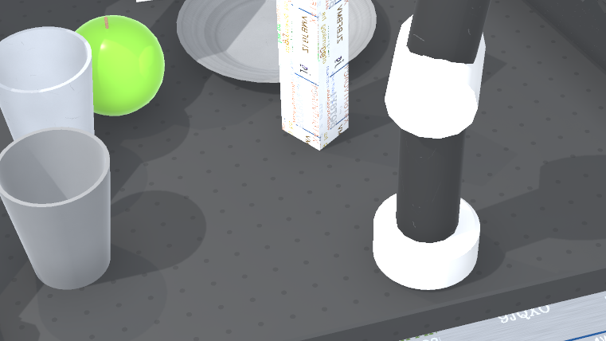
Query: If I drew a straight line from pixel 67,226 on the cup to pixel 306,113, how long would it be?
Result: It comes to 228 millimetres.
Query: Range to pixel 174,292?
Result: Close to 892 millimetres.
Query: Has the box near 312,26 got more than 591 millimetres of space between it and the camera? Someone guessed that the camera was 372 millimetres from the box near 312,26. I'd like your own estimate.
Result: yes
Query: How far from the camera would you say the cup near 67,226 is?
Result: The cup near 67,226 sits about 842 millimetres away.
